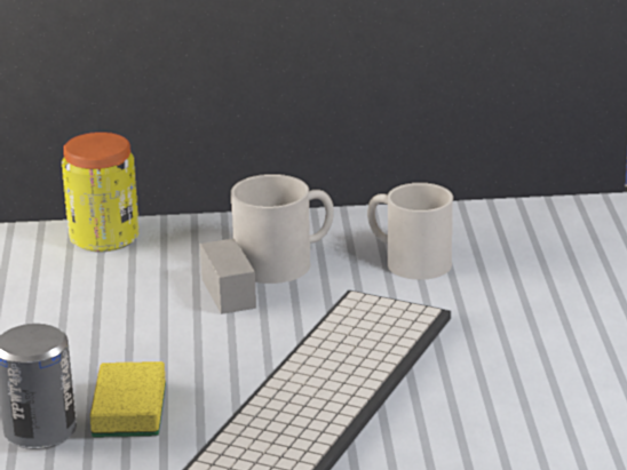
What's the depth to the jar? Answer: About 2.24 m
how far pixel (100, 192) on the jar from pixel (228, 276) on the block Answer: About 0.22 m
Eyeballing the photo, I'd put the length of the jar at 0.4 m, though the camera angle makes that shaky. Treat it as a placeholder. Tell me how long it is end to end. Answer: About 0.14 m
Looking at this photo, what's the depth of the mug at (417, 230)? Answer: About 2.2 m
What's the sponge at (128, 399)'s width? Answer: About 0.07 m
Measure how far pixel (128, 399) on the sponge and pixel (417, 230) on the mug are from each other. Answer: About 0.44 m
